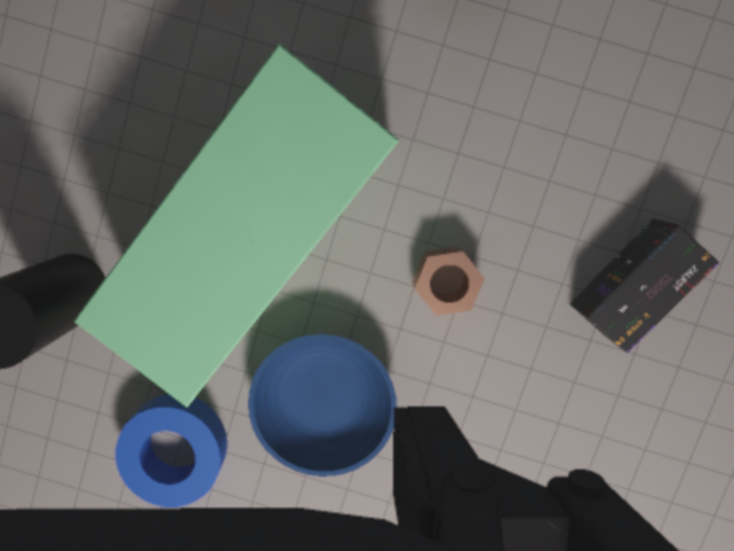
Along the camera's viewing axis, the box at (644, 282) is 30.8 cm out.
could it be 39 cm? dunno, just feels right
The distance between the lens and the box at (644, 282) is 30.8 cm.
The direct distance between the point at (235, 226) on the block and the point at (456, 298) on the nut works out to 13.1 cm.
